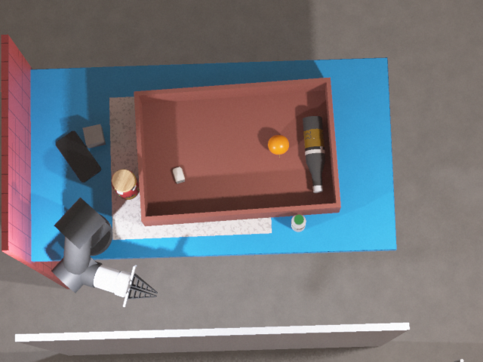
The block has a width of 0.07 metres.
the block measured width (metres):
0.07
